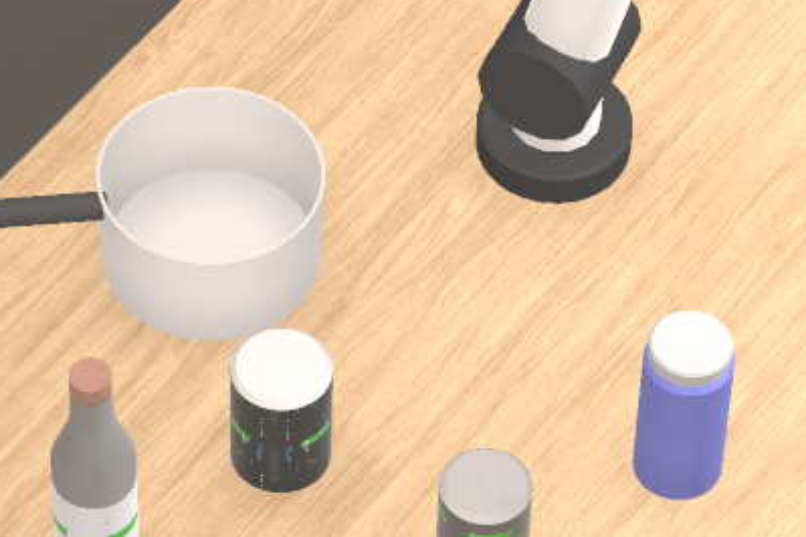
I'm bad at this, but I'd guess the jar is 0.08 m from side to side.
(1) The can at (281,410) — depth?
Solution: It's 3.76 m away.
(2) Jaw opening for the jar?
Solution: roughly 0.06 m
